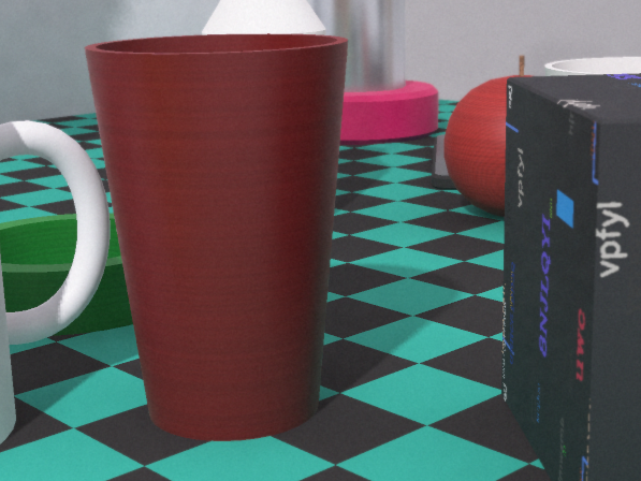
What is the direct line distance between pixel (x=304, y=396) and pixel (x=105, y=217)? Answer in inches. 3.3 inches
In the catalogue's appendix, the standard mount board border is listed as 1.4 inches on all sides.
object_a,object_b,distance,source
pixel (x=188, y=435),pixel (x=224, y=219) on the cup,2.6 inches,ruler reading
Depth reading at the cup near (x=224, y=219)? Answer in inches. 11.6 inches
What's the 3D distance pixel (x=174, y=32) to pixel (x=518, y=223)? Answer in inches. 31.1 inches
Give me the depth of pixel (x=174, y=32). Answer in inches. 41.6 inches
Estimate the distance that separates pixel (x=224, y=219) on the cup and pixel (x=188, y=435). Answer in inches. 2.6 inches
